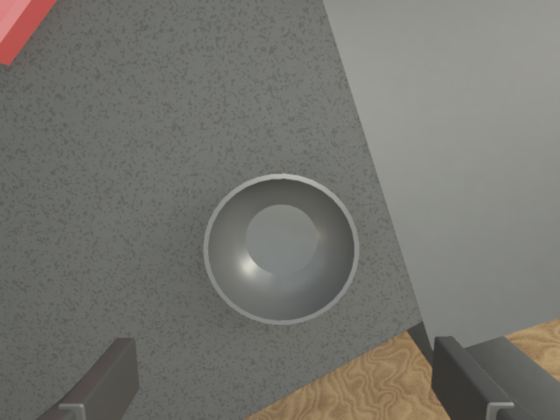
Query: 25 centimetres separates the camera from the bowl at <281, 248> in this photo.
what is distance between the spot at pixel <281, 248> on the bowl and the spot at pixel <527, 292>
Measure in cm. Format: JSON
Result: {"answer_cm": 18.3}
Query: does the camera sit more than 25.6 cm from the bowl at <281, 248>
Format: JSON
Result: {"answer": false}
